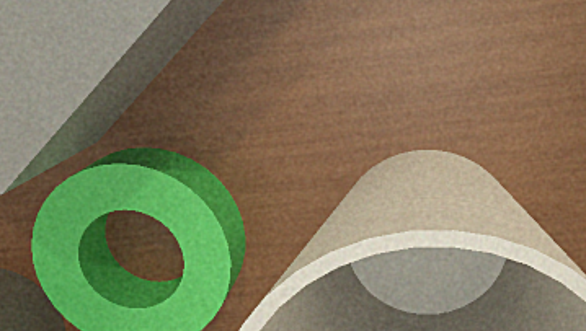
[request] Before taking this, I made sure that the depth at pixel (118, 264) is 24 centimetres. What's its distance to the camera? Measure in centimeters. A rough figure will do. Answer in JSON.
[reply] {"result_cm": 24}
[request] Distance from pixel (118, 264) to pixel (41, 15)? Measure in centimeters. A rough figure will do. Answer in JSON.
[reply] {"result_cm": 10}
